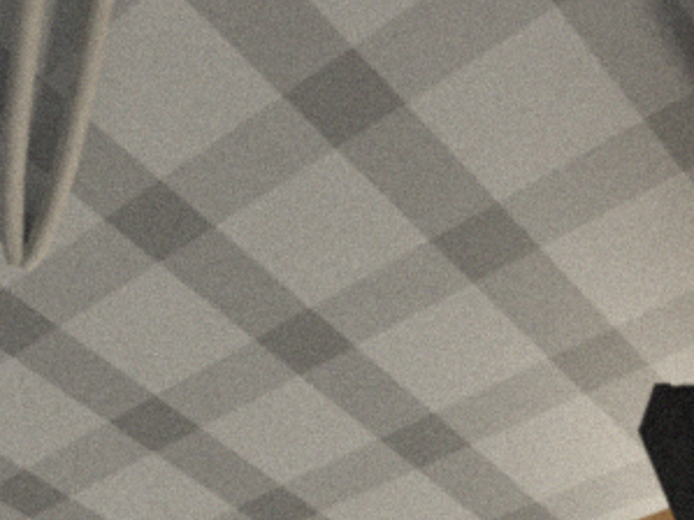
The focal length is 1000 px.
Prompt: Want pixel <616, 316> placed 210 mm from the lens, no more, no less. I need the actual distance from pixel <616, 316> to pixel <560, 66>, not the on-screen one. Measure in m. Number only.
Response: 0.079

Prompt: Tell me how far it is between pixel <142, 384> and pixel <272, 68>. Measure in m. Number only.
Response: 0.107

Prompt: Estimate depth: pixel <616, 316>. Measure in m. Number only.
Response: 0.261

